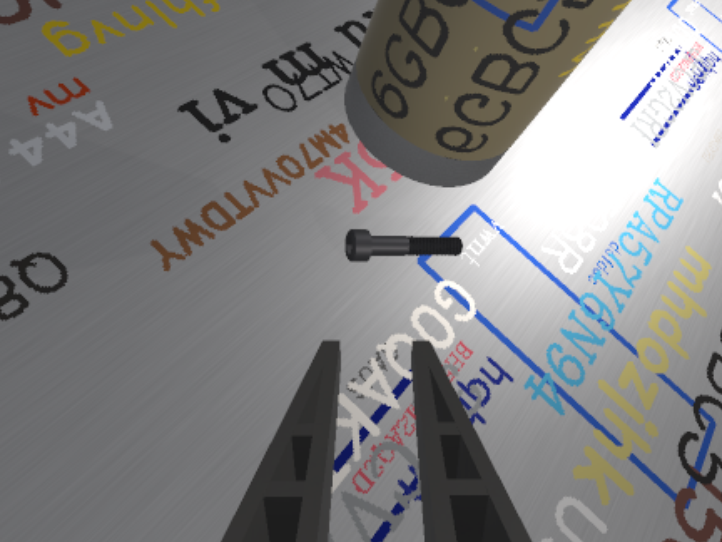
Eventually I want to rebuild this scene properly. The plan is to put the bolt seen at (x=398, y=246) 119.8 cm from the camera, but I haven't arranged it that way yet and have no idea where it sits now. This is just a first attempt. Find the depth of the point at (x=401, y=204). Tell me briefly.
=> The camera sees the point at (x=401, y=204) at a depth of 17.4 cm.
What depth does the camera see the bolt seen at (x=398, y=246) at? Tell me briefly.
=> Seen from the camera, the bolt seen at (x=398, y=246) lies at a depth of 15.8 cm.
